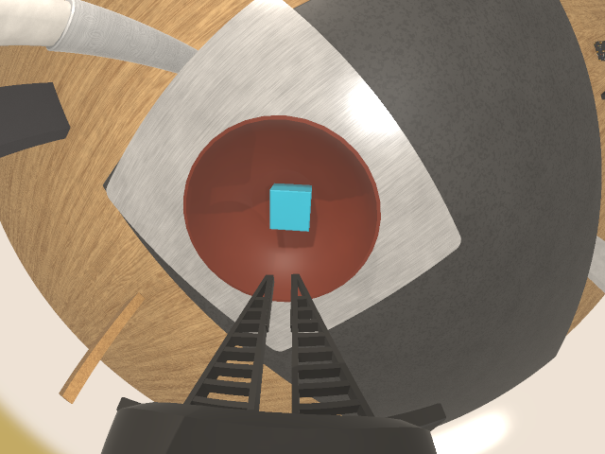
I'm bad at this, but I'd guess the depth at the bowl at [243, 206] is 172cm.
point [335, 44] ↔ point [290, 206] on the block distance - 15.8cm
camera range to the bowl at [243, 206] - 23.3cm
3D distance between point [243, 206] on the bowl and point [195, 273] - 12.4cm
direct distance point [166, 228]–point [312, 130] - 20.9cm
